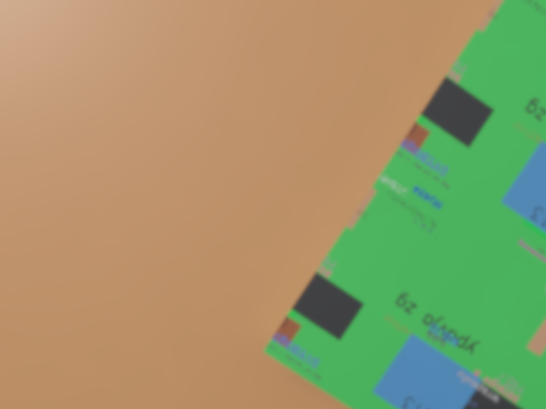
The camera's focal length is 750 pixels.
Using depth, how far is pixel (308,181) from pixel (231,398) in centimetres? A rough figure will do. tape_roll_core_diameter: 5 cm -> 9
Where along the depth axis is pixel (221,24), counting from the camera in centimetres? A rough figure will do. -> 29
